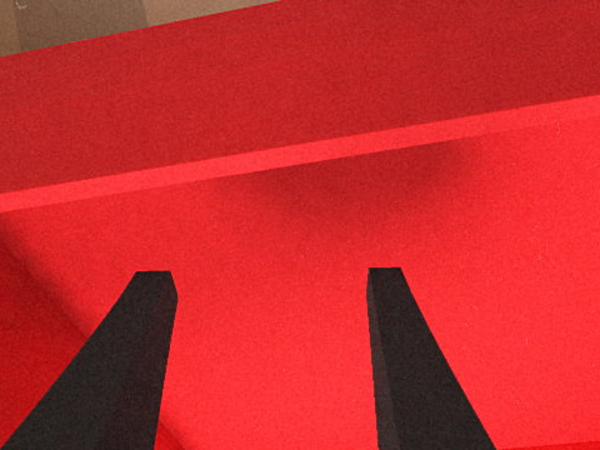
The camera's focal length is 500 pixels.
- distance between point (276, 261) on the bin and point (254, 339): 0.056 metres
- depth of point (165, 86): 0.112 metres
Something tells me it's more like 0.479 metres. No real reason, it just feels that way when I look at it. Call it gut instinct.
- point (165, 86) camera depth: 0.112 metres
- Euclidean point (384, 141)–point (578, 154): 0.117 metres
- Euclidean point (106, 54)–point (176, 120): 0.052 metres
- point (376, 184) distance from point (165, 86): 0.088 metres
